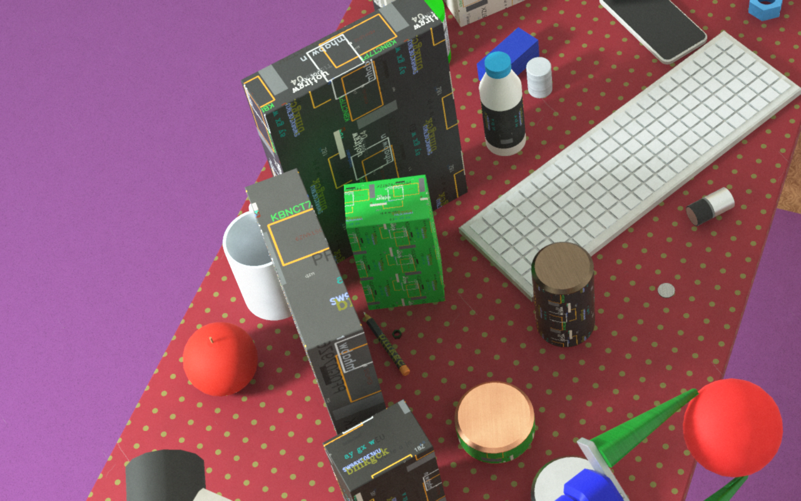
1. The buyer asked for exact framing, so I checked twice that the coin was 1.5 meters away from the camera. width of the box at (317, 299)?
around 0.05 meters
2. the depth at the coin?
1.5 meters
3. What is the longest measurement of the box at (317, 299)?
around 0.24 meters
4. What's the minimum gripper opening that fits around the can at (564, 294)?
around 0.06 meters
